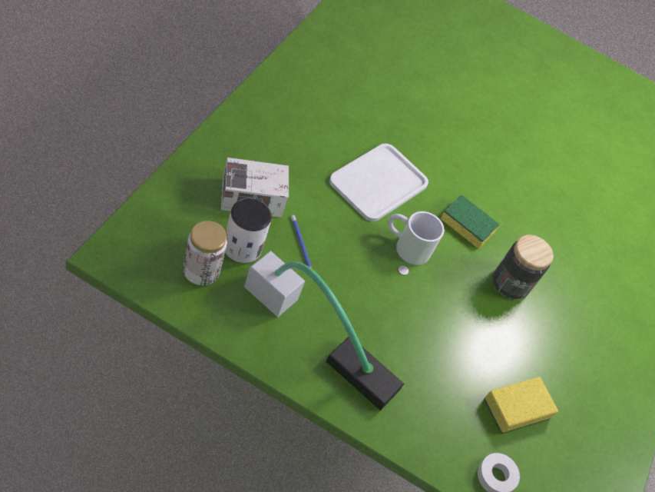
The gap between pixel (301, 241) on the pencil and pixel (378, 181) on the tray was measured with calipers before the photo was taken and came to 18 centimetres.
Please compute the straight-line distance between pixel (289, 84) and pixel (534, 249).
48 centimetres

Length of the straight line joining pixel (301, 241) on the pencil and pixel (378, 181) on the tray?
18 centimetres, as you mentioned.

